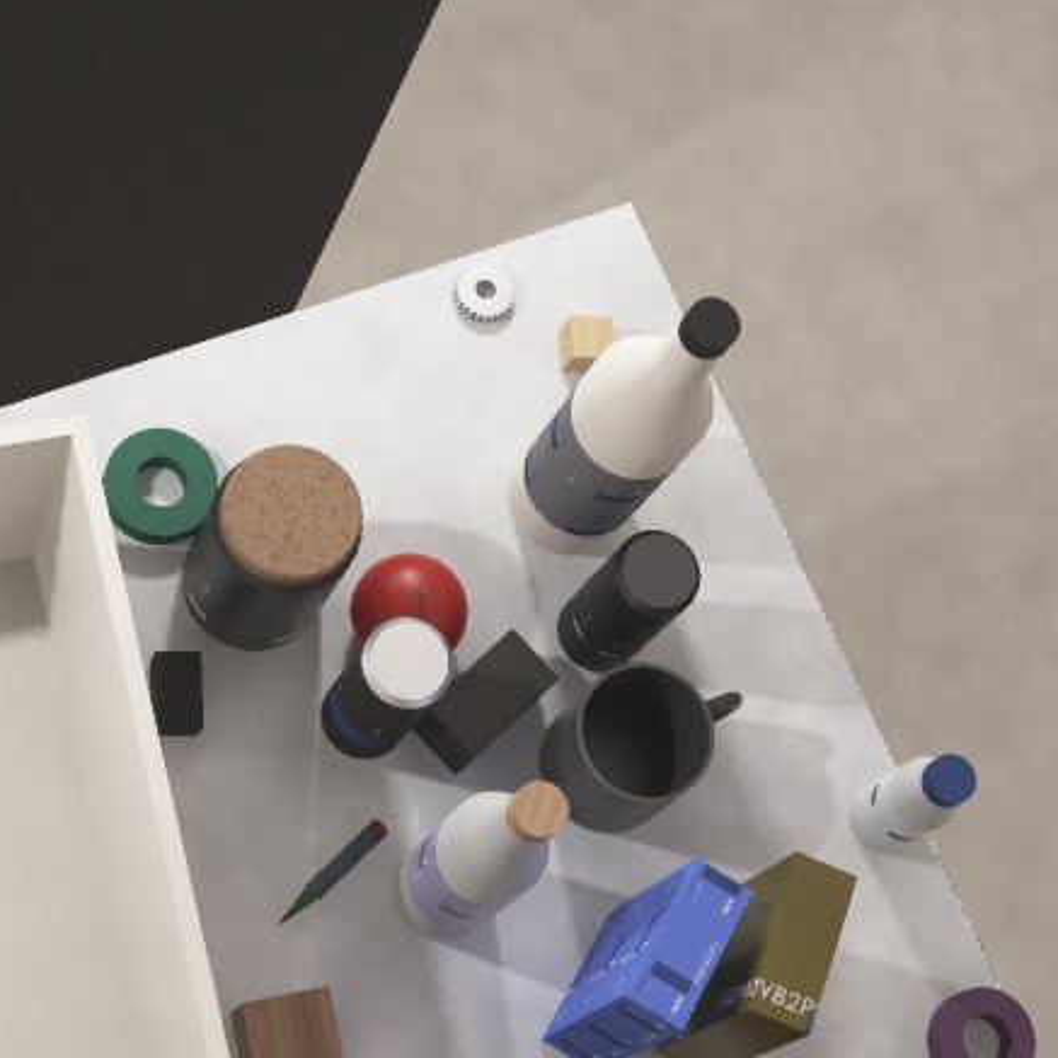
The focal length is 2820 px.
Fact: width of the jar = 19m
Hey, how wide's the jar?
19m can't be right. It looks like about 0.08m.

